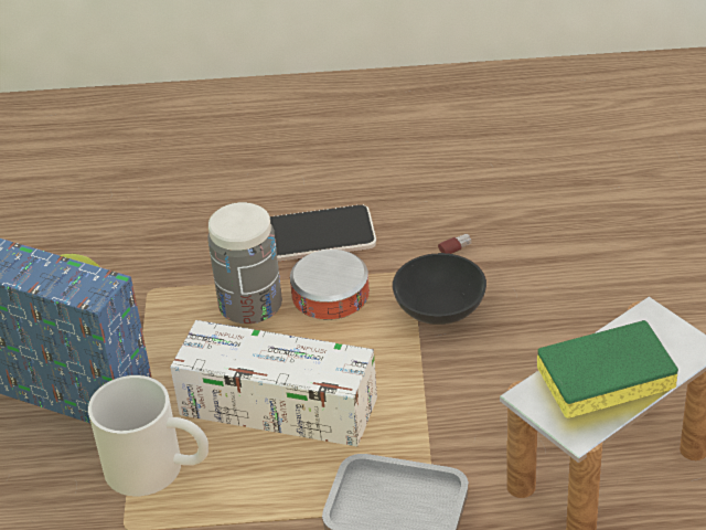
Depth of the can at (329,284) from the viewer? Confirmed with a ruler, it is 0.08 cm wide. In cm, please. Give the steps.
0.08 cm can't be right, so I'll go by the picture.
True span ≈ 8.4 cm
Edge pixels: (290, 284), (368, 284)
Span in the image = 368 - 290 = 78 px
Focal length ≈ 1530 px
Distance = focal length * true span / span in the image = 1530 * 8.4 / 78 = 164.8 cm
